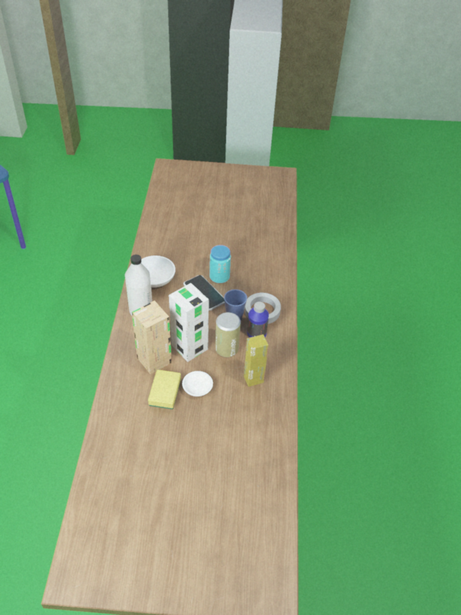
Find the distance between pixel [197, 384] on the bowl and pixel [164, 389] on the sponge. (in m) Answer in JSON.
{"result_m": 0.1}
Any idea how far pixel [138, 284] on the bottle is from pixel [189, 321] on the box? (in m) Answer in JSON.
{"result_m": 0.22}
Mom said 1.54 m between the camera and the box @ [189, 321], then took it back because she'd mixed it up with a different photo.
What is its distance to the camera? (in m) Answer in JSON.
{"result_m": 1.66}
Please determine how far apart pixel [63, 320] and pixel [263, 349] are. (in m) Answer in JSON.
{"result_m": 1.63}
